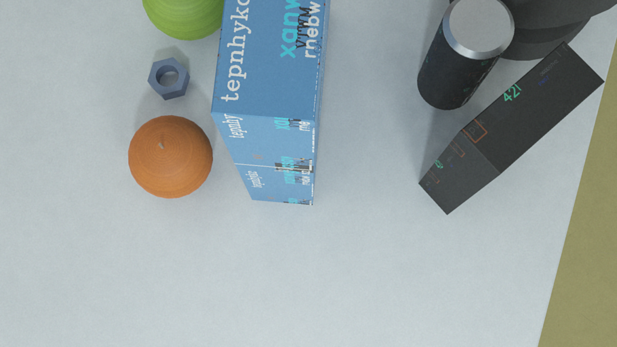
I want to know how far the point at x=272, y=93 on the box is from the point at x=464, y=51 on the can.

0.202 m

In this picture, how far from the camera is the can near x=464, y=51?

0.505 m

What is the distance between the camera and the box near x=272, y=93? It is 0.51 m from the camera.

0.51 m

